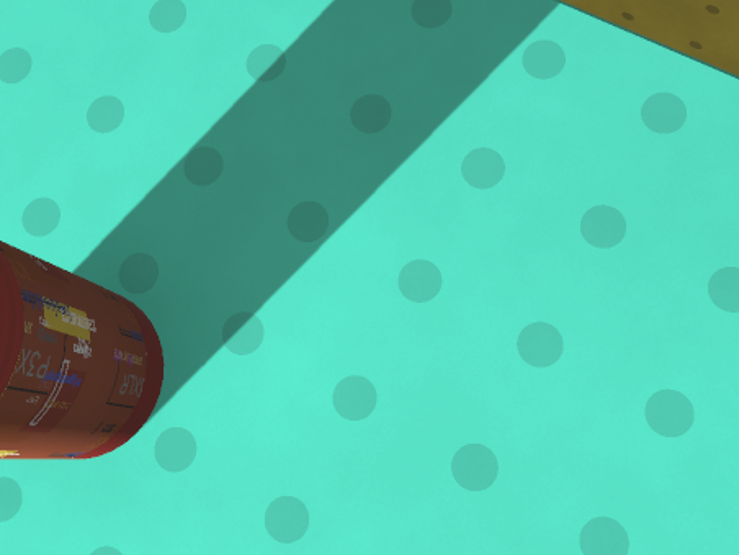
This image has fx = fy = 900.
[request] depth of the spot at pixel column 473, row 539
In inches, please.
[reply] 10.2 inches
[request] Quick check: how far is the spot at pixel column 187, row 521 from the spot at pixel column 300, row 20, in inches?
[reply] 6.5 inches
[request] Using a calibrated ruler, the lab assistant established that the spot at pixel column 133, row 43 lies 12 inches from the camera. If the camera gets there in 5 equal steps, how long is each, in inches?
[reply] 2.4 inches
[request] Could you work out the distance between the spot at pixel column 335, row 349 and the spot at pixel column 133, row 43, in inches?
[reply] 5 inches
